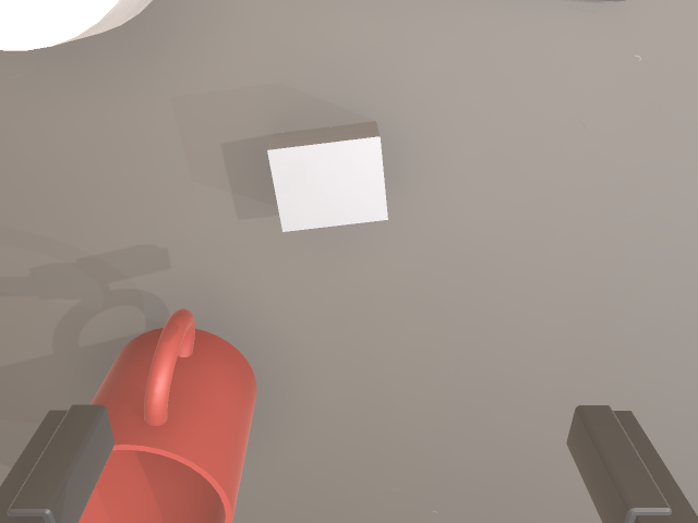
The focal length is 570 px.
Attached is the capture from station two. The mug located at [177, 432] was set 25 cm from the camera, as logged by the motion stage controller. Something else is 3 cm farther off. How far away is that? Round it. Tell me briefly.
It works out to 28 cm.
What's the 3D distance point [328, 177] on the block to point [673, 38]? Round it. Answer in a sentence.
Between point [328, 177] on the block and point [673, 38], the distance is 16 cm.
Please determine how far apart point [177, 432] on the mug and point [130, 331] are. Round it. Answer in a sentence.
In the real scene, point [177, 432] on the mug and point [130, 331] are separated by 9 cm, point to point.
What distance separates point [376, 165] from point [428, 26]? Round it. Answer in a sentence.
Measured in 3D, the distance from point [376, 165] to point [428, 26] is 6 cm.
